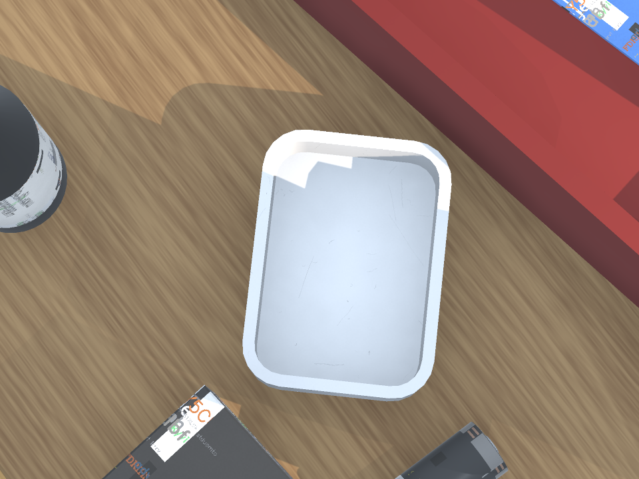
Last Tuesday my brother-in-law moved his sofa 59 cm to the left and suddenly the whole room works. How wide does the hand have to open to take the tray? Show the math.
Depth ~ 68.5 cm
Endpoints: (252, 255), (442, 275)
Size in the image = sqrt((442 - 252)**2 + (275 - 255)**2) = 191 px
Focal length ~ 1600 px
Physical size = depth * size in the image / focal length = 68.5 * 191 / 1600 = 8.2 cm
